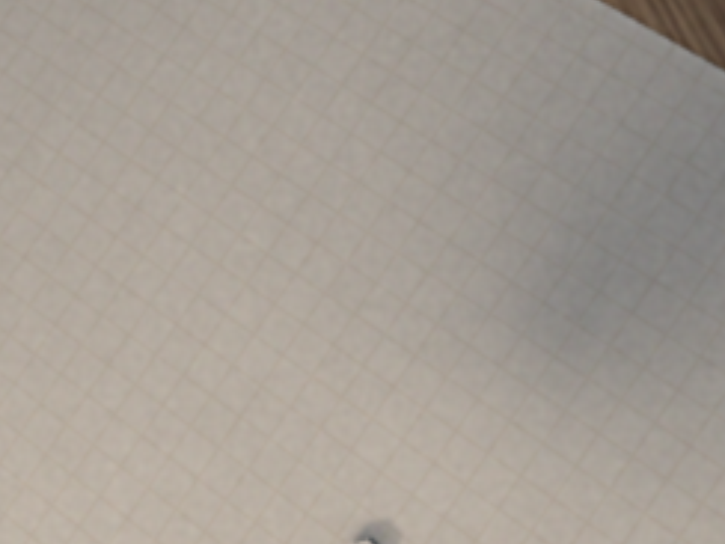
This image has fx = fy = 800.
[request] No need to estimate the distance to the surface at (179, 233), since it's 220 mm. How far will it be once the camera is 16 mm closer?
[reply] 204 mm
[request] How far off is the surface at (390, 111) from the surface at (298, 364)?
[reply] 70 mm
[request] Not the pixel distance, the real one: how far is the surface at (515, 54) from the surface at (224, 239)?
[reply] 89 mm
